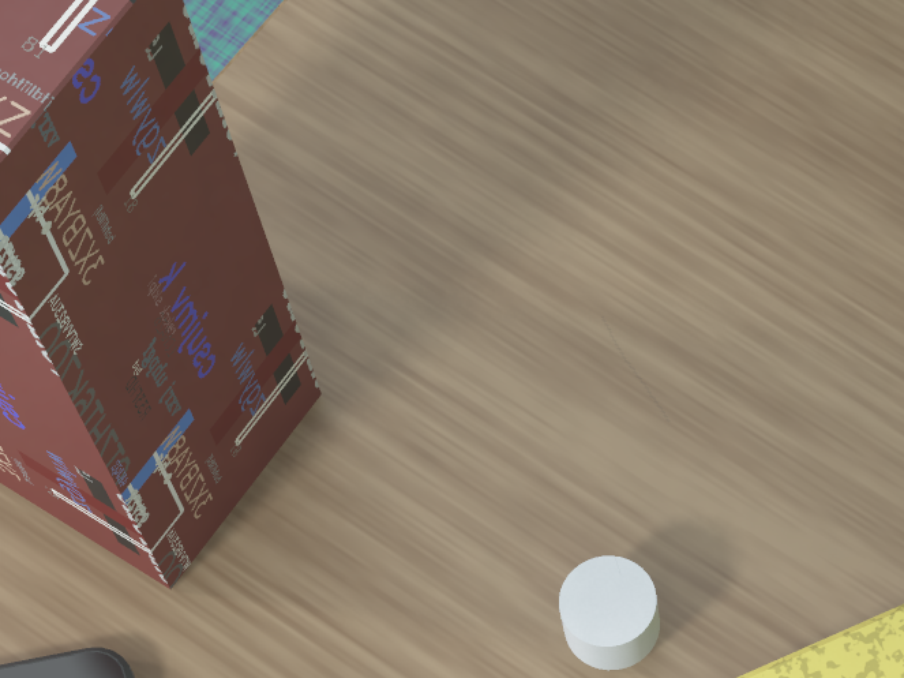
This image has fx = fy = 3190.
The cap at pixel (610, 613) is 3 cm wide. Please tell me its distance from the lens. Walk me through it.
Actual size = 3.0 cm (your figure)
Edges: (562, 622), (657, 603)
Size in pixels = sqrt((657 - 562)^2 + (622 - 603)^2) = 97 px
Depth = focal length * actual size / size in pixels = 3190 * 3.0 / 97 = 98.7 cm
